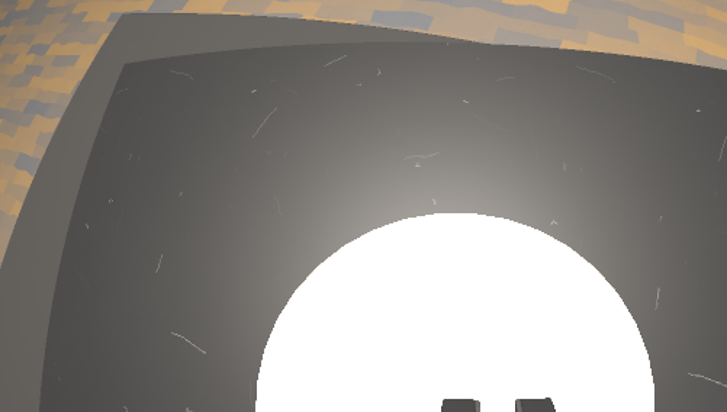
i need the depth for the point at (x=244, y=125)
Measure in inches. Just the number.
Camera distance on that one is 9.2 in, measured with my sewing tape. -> 9.2
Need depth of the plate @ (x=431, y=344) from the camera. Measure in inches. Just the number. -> 6.8
